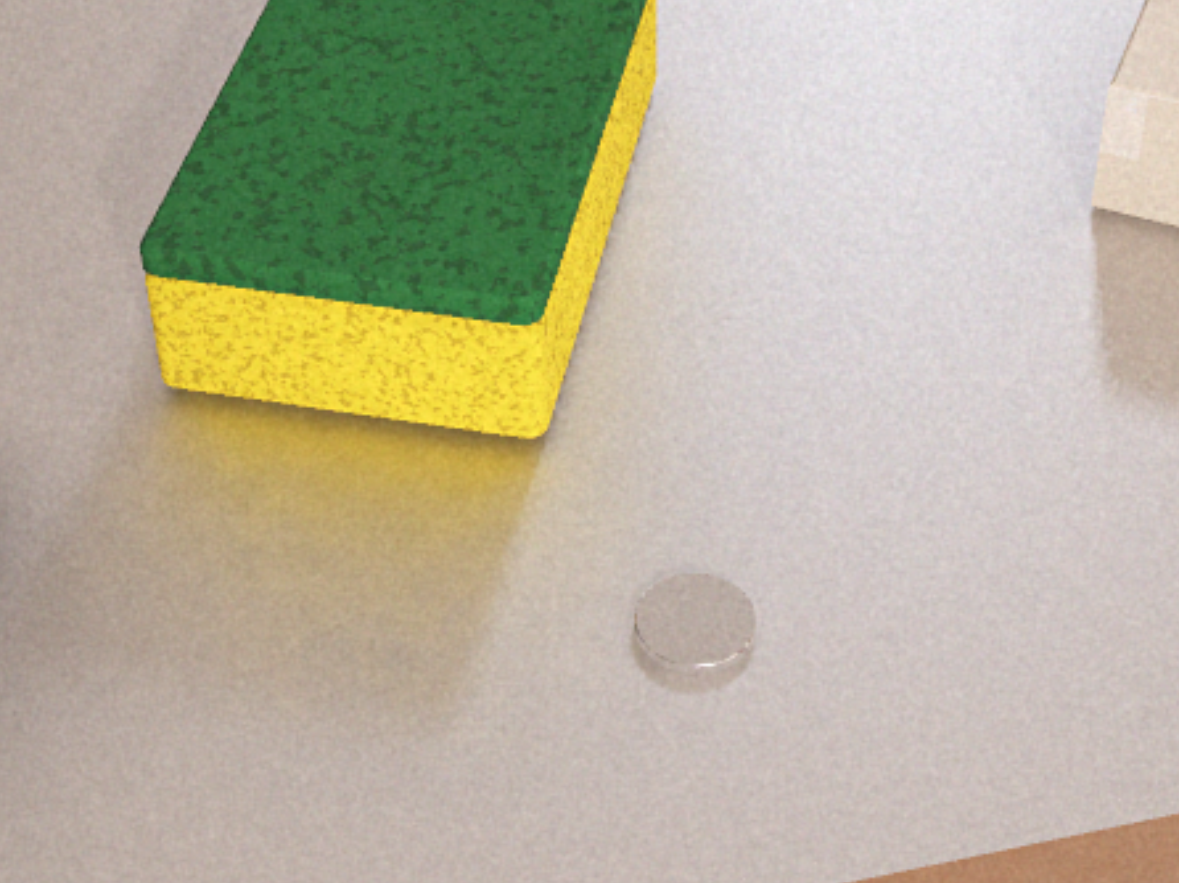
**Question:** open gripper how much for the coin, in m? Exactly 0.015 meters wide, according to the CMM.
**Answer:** 0.015 meters

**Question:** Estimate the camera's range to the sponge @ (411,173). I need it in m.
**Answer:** 0.345 meters

